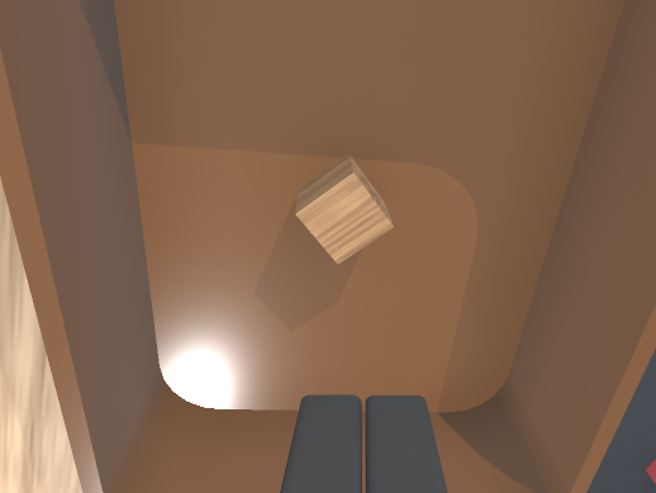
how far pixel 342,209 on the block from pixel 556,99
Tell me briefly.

The distance is about 10.9 centimetres.

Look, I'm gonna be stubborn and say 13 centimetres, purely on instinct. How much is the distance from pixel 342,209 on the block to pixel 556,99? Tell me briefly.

The distance is about 10.9 centimetres.

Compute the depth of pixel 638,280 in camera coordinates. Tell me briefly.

That's 16.9 centimetres.

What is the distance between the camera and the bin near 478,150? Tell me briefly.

Roughly 21.3 centimetres.

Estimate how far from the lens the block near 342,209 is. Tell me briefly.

Close to 19.3 centimetres.

